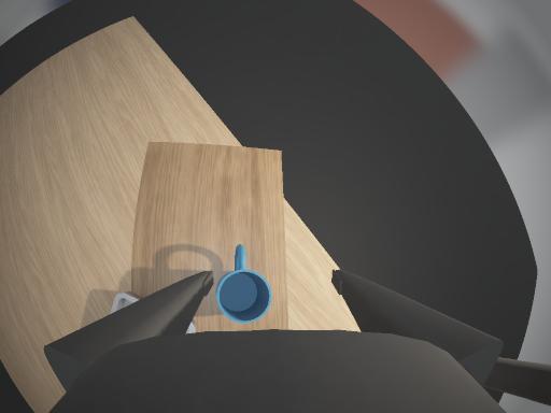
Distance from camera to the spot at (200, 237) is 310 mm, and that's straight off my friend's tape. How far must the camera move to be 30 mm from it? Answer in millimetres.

280 mm.

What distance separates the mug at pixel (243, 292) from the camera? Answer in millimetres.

Approximately 300 mm.

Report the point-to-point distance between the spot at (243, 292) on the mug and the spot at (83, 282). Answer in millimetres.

Approximately 240 mm.

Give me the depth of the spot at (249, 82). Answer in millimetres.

Approximately 1410 mm.

